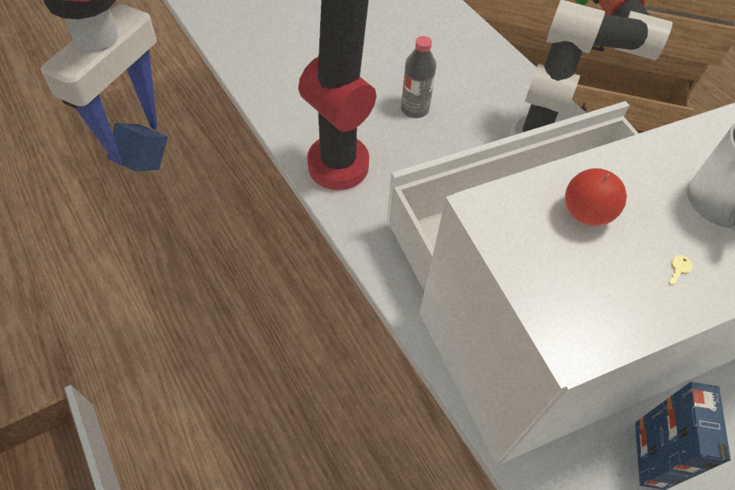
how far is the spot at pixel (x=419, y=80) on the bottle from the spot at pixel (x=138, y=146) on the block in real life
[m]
Around 0.588 metres.
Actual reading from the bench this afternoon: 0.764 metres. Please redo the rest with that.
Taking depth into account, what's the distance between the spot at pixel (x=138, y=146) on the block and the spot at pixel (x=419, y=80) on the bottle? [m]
0.764 metres.
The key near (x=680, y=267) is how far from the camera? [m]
Around 0.891 metres.
